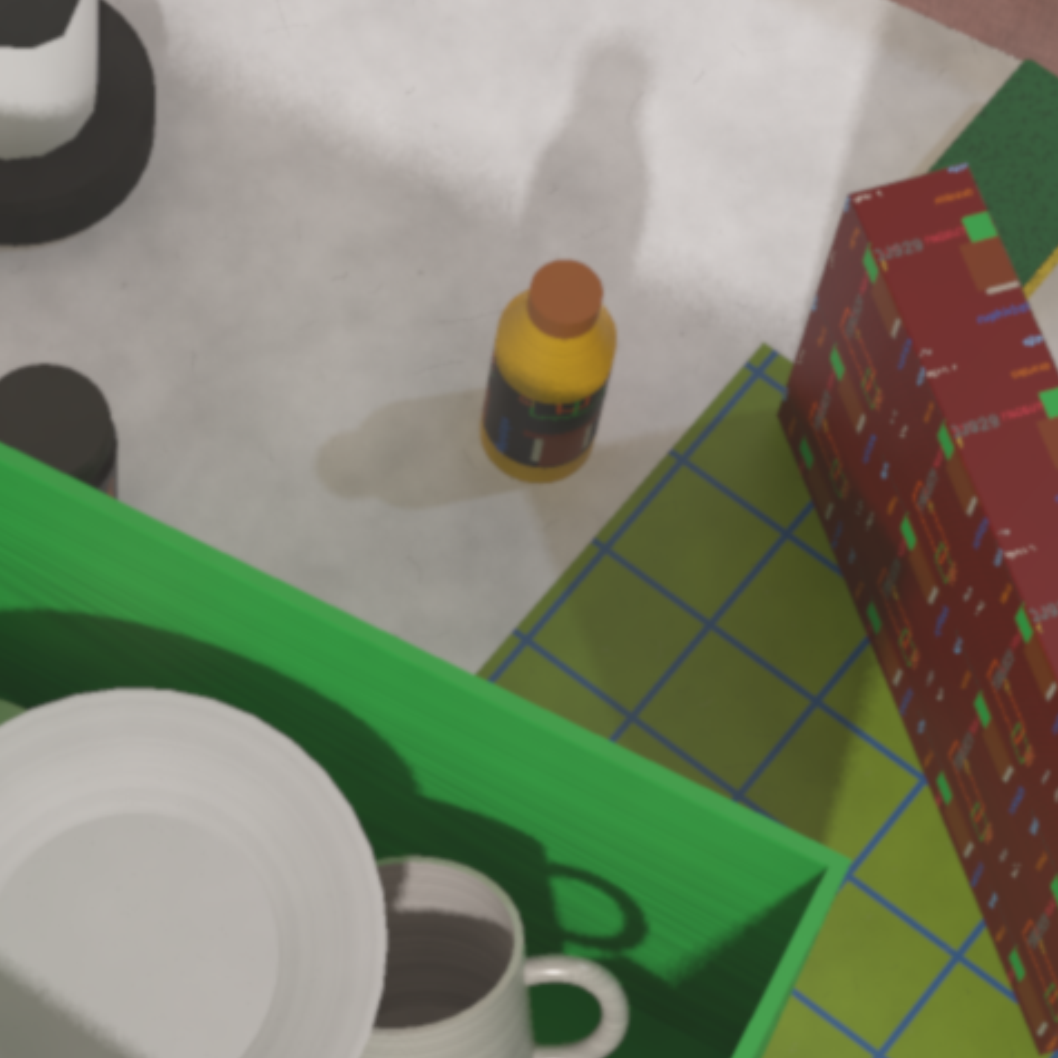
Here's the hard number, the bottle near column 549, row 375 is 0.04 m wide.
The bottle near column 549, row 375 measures 0.04 m across.
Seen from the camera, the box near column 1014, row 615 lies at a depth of 1.31 m.
